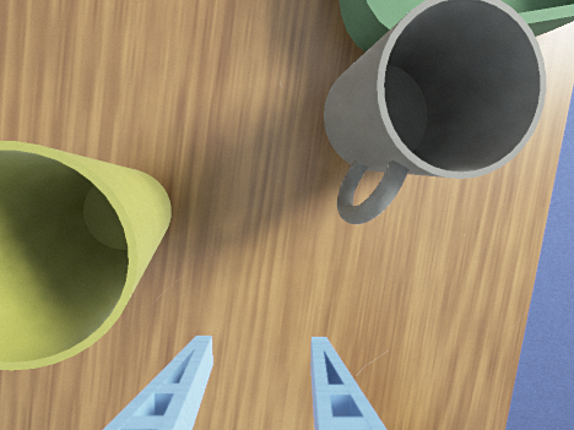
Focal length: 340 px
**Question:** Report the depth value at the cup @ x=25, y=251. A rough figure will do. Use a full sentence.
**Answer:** The camera sees the cup @ x=25, y=251 at a depth of 17 cm.

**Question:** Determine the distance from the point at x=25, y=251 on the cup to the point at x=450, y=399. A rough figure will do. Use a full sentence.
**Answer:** The segment joining the point at x=25, y=251 on the cup and the point at x=450, y=399 has a length of 31 cm.

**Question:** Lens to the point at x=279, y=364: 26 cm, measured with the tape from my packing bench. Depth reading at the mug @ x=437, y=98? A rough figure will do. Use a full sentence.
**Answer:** Seen from the camera, the mug @ x=437, y=98 lies at a depth of 22 cm.

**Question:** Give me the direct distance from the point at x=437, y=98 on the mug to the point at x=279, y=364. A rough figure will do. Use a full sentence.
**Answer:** A string stretched from the point at x=437, y=98 on the mug to the point at x=279, y=364 would measure 22 cm.

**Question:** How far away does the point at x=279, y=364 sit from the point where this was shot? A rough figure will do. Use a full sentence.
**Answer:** Seen from the camera, the point at x=279, y=364 lies at a depth of 26 cm.

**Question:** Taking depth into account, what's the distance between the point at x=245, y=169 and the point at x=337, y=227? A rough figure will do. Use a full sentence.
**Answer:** Between the point at x=245, y=169 and the point at x=337, y=227, the distance is 8 cm.

